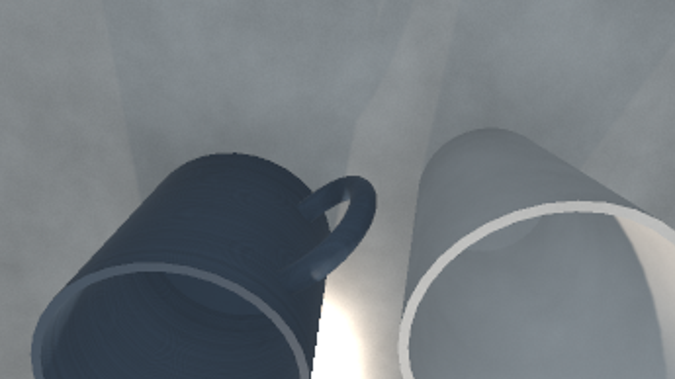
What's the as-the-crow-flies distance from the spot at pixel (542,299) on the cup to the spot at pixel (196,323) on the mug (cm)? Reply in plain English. In the real scene, the spot at pixel (542,299) on the cup and the spot at pixel (196,323) on the mug are separated by 16.4 cm, point to point.
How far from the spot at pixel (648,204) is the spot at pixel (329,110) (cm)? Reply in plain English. The distance from the spot at pixel (329,110) to the spot at pixel (648,204) is 15.9 cm.
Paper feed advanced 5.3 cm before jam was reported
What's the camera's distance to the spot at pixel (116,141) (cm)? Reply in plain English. The distance between the lens and the spot at pixel (116,141) is 26.5 cm.
